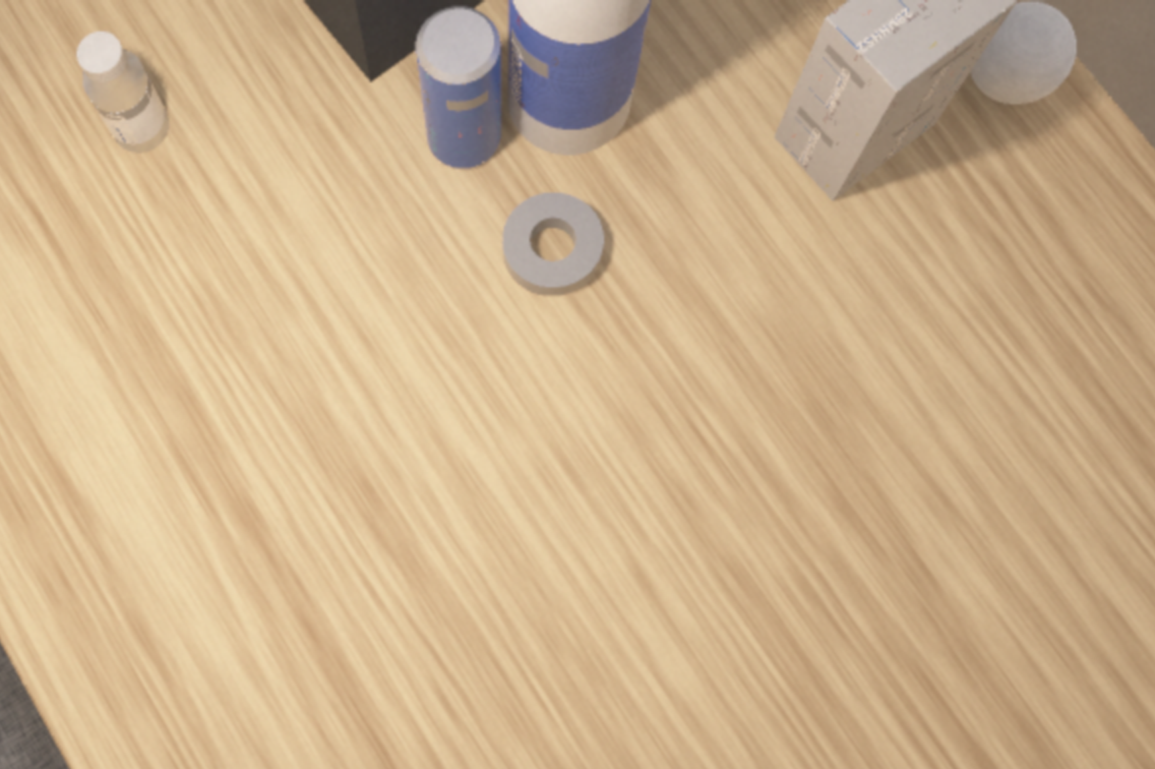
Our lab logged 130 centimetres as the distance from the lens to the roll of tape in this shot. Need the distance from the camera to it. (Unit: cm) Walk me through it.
Distance ≈ 130.0 cm (as stated)
Answer: 130.0 cm
